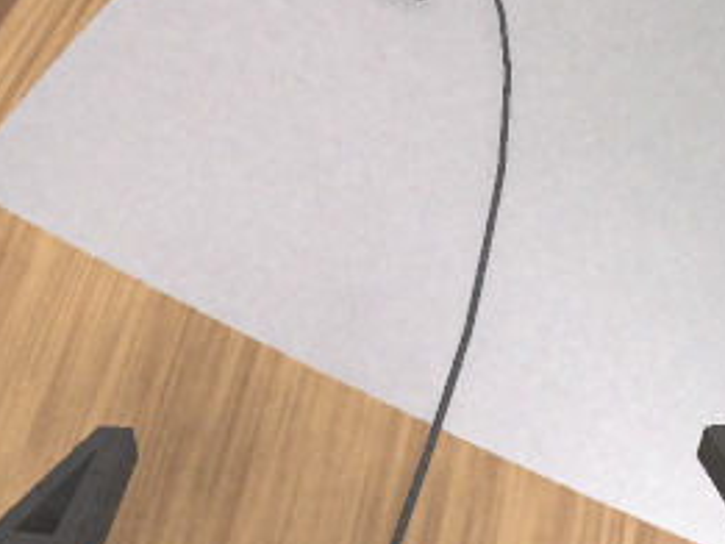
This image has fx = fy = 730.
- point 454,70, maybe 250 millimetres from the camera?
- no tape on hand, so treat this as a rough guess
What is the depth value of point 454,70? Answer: It's 294 millimetres away.
